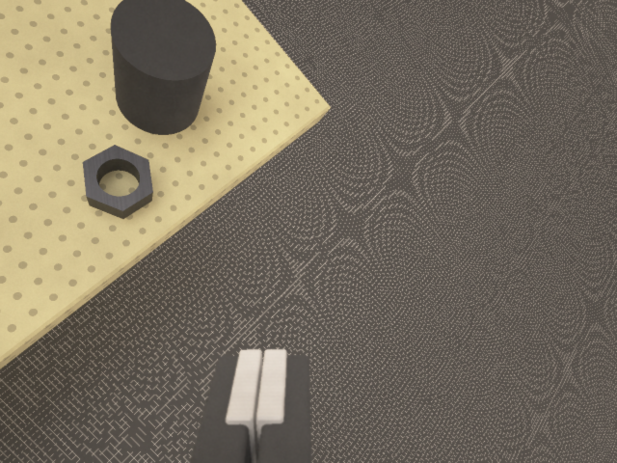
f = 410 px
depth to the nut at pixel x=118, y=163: 26.9 cm.
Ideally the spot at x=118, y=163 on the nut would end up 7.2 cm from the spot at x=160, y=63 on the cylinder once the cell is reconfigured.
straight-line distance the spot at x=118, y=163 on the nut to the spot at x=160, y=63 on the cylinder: 7.4 cm.
